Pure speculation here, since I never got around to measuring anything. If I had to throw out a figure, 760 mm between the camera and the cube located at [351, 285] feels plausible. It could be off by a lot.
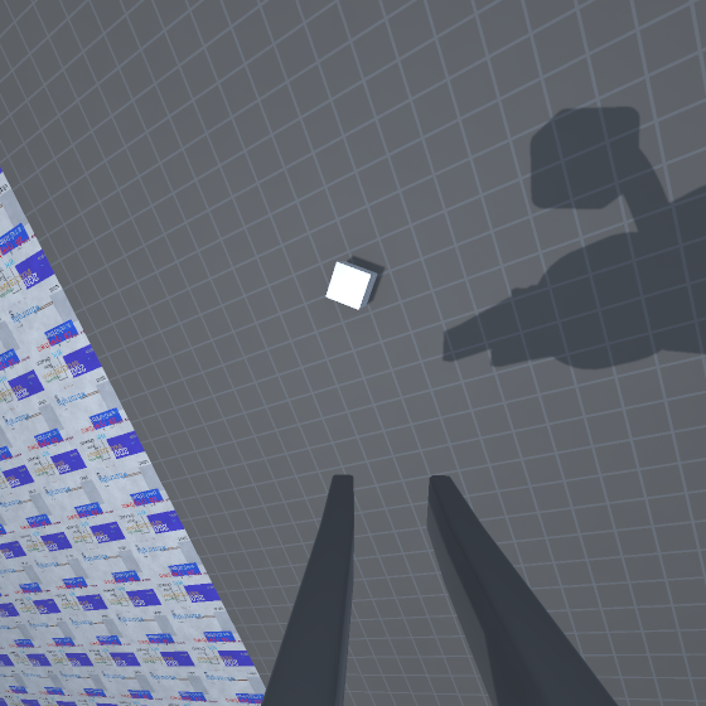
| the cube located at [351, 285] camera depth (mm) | 226 |
